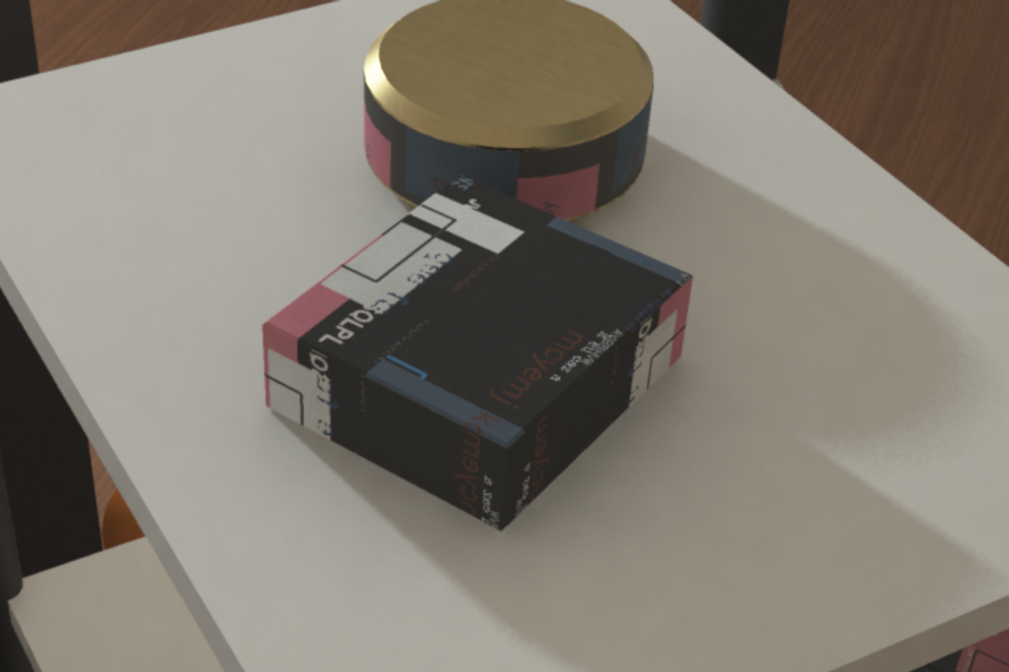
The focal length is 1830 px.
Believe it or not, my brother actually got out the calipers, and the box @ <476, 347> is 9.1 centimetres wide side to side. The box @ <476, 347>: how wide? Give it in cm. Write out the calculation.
True size = 9.1 cm (given)
So the width is 9.1 cm.
